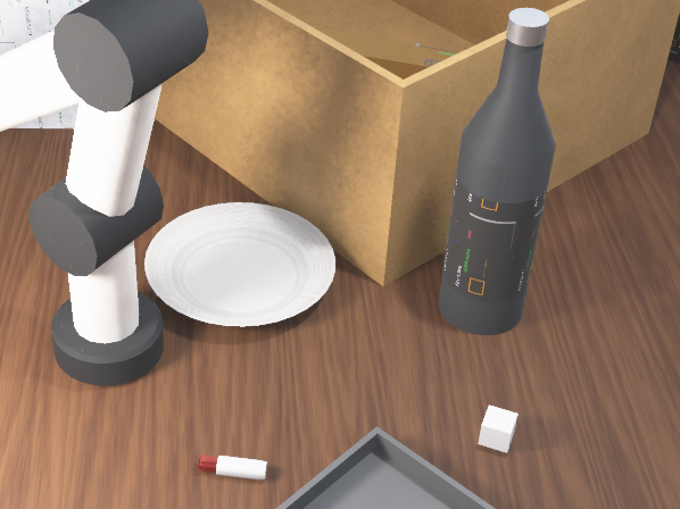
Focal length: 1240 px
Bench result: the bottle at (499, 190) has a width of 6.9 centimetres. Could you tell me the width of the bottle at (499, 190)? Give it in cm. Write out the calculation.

True size ~ 6.9 cm (as stated)
Answer: 6.9 cm
